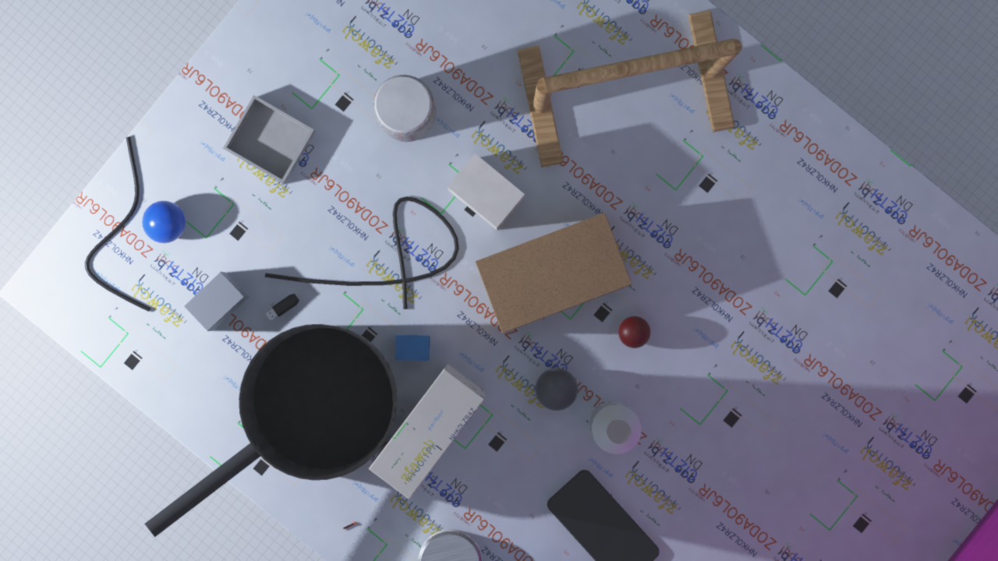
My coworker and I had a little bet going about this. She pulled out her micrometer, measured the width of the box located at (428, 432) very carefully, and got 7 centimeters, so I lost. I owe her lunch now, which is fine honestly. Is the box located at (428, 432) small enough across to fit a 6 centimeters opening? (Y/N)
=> N.
